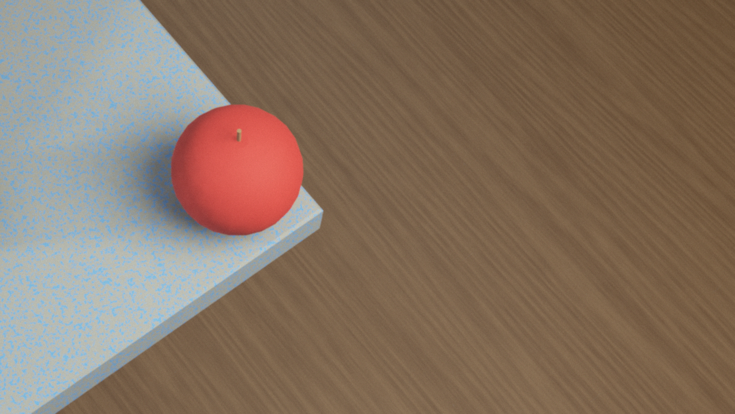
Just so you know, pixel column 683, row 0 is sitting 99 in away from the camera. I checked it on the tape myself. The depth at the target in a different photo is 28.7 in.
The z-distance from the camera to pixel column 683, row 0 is 99 in.
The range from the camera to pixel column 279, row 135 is 29.6 in.
